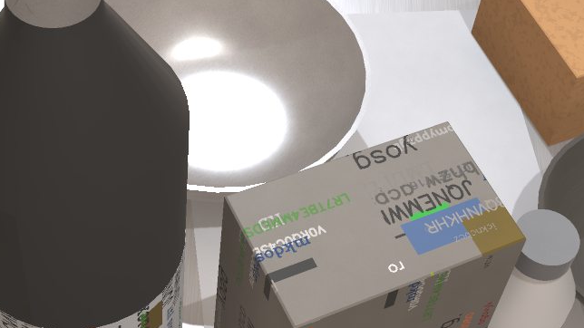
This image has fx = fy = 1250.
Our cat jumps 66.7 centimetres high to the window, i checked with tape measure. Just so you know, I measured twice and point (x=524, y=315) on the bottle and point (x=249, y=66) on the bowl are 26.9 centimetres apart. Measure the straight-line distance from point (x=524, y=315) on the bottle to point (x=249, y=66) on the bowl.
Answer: 26.9 centimetres
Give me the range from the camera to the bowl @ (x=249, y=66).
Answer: roughly 76.3 centimetres
